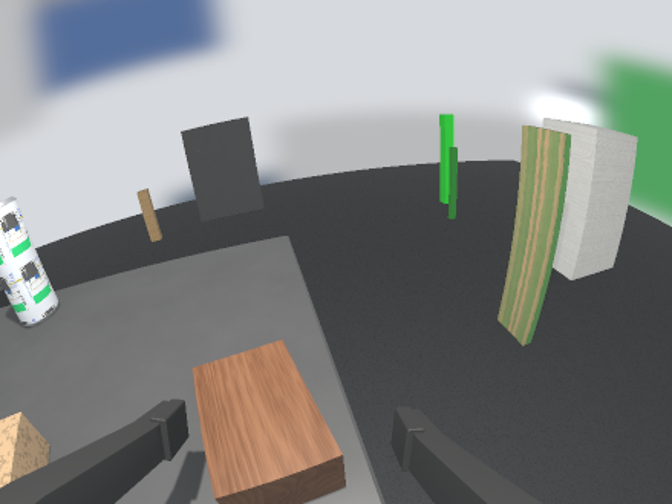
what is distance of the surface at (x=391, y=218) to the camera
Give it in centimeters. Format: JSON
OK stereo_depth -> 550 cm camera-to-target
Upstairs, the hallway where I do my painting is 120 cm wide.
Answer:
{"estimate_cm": 550}
